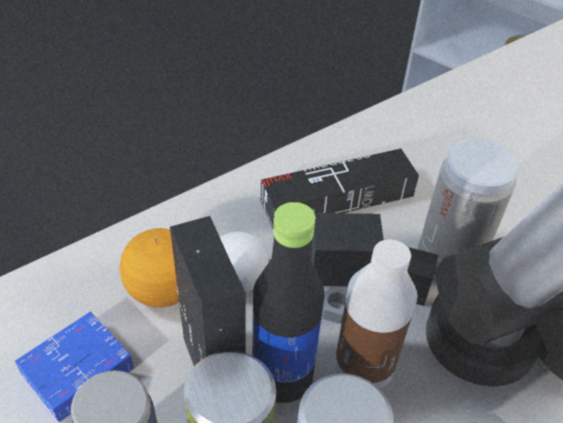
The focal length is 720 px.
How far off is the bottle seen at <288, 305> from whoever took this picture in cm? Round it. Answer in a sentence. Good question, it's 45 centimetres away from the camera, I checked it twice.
That's 45 centimetres.
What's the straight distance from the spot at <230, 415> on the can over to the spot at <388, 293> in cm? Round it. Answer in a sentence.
It comes to 13 centimetres.
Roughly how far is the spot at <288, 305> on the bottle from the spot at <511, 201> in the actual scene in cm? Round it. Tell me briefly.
Straight line: 33 centimetres.
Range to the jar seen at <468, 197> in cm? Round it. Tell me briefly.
Depth: 55 centimetres.
